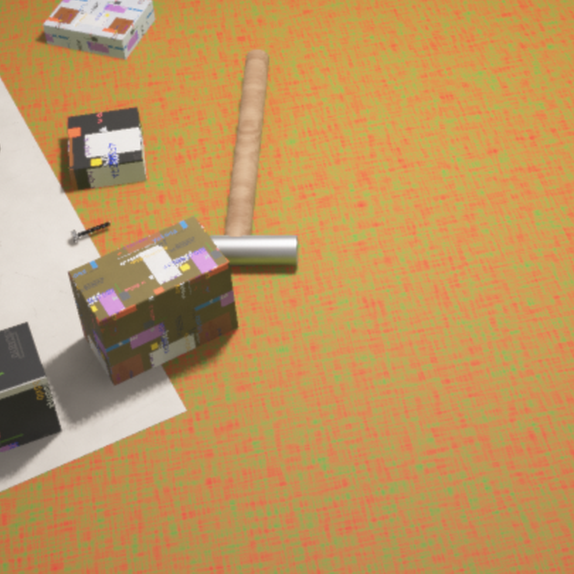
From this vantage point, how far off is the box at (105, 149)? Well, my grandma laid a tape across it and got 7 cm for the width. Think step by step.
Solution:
Physical size ≈ 7.0 cm, as given
Opposite edges: (68, 154), (142, 143)
Size in the image = √((142 − 68)² + (154 − 143)²) = 75 px
Focal length ≈ 1410 px
Distance from the camera = focal length × physical size ÷ size in the image = 1410 × 7.0 ÷ 75 = 131.6 cm
